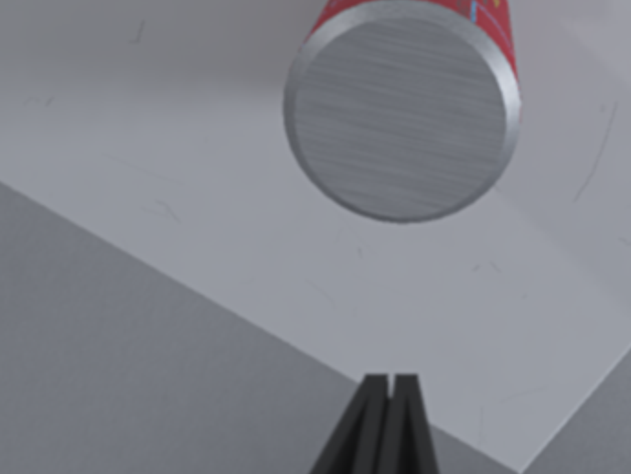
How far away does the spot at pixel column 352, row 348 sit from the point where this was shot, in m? About 0.456 metres from the camera.
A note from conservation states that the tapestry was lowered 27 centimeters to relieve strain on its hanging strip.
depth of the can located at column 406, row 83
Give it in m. Approximately 0.271 metres.
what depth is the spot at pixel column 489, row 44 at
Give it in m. Around 0.266 metres.
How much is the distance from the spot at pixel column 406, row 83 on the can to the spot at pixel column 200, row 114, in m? Around 0.161 metres.
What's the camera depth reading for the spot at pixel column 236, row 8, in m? Estimated at 0.395 metres.
